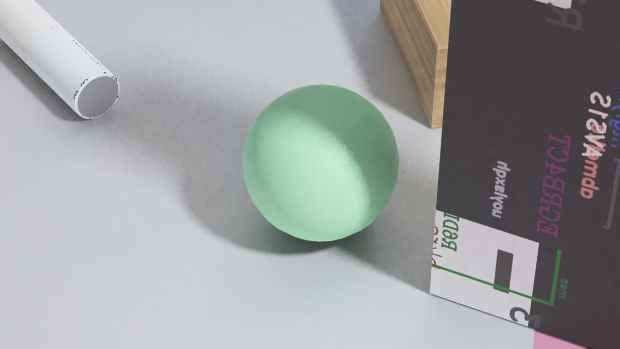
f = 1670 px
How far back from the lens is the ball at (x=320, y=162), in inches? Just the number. 22.7
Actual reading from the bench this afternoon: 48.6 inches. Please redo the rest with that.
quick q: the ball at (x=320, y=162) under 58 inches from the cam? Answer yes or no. Yes
